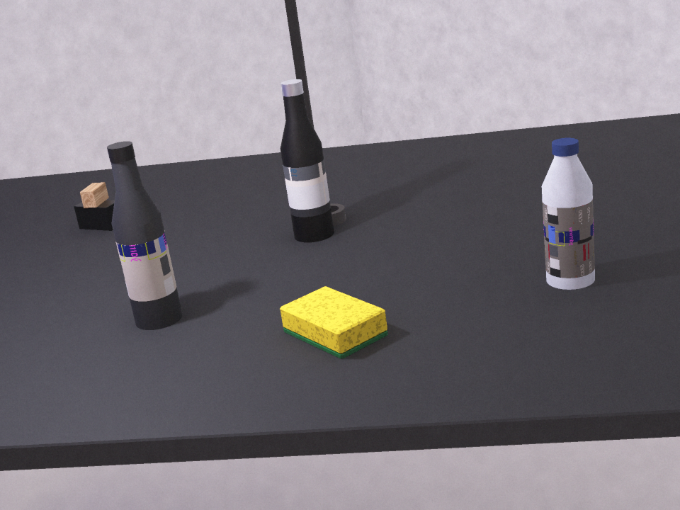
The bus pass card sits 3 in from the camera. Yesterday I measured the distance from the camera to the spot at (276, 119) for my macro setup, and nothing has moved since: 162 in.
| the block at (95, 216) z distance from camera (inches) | 63 |
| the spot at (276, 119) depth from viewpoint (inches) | 162 |
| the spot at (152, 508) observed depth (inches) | 94 |
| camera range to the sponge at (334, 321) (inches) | 43 |
